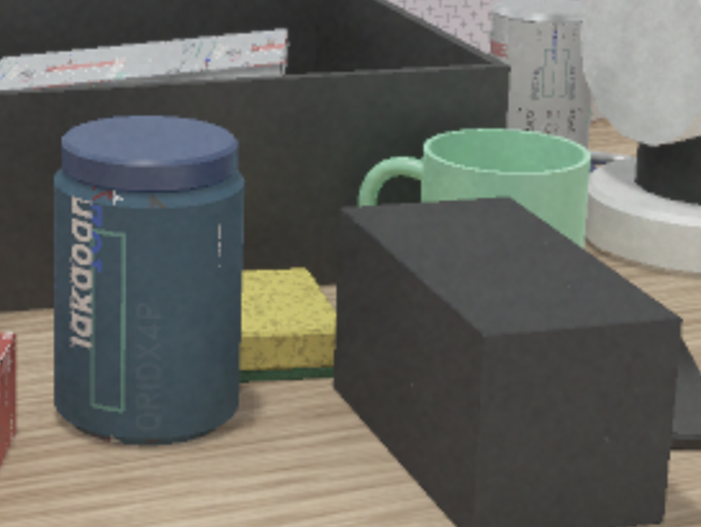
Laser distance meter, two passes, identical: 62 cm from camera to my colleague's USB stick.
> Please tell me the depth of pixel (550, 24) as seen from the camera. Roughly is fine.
It's roughly 127 cm from the lens.
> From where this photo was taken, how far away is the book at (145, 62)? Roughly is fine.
That's 120 cm.
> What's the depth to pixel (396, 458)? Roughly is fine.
I'd say 93 cm.
